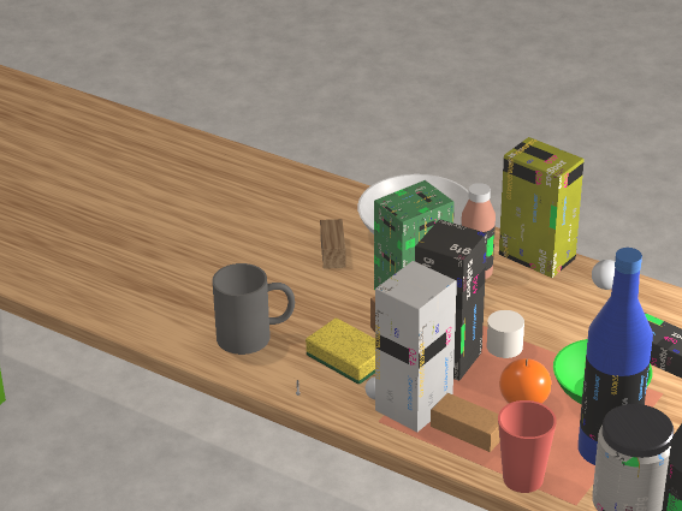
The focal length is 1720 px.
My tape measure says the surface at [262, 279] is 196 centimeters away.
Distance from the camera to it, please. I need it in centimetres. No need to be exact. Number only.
196
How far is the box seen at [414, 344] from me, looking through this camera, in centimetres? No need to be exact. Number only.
179
